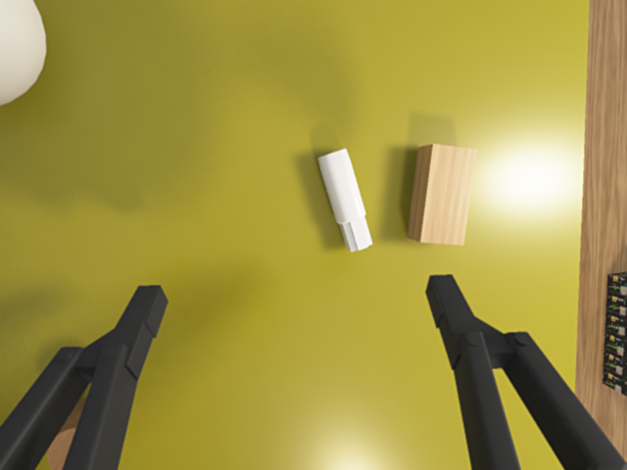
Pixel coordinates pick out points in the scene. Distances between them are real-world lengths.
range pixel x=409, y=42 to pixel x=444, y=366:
0.18m.
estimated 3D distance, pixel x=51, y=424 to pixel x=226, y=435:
0.1m.
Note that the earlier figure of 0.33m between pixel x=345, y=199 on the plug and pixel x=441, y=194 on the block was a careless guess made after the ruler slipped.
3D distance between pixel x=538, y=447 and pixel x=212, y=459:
0.2m.
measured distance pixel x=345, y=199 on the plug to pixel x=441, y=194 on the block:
0.05m.
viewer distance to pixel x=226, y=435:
0.19m.
